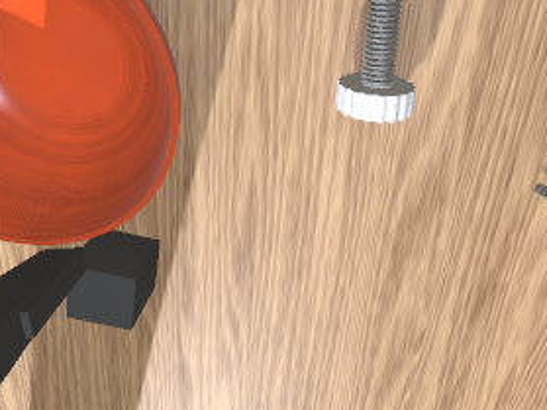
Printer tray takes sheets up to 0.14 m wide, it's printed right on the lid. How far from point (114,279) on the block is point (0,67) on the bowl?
0.129 m
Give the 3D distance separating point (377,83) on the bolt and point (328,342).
0.193 m
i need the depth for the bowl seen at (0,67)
0.287 m
